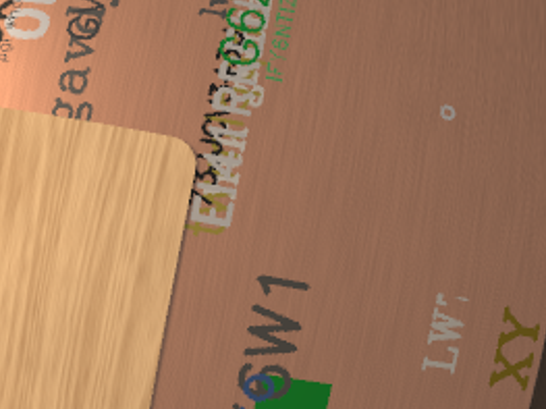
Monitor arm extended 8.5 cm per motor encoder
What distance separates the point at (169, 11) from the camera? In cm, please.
24.3 cm
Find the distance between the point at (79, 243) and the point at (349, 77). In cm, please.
13.9 cm
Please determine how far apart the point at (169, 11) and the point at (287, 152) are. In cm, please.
8.2 cm
